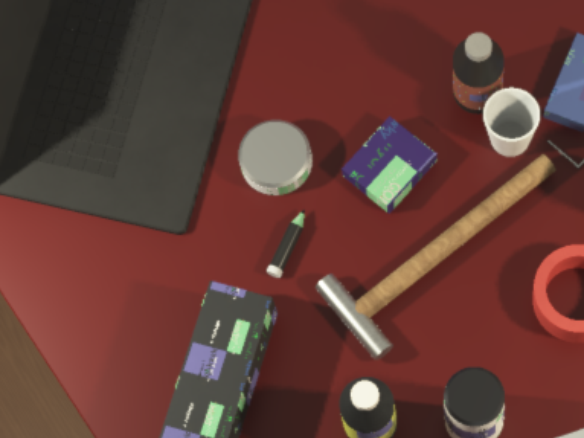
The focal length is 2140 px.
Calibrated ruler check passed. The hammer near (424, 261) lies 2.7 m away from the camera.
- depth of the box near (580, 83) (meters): 2.75
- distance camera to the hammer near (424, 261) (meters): 2.7
